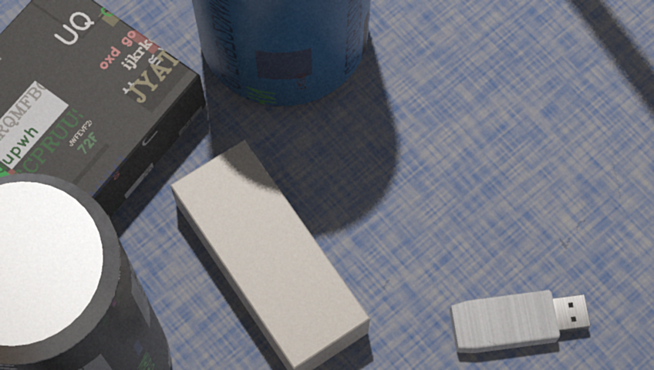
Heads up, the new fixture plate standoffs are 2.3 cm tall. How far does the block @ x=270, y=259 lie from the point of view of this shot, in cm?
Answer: 46.4 cm
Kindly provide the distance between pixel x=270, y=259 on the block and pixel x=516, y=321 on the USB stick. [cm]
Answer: 9.1 cm
